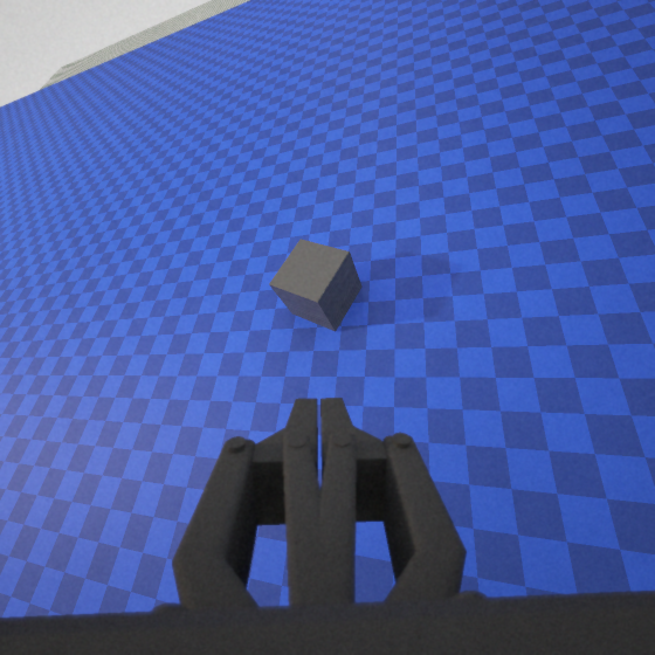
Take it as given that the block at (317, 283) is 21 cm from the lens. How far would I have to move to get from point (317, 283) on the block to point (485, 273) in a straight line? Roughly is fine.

12 cm

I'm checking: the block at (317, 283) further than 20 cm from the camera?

Yes

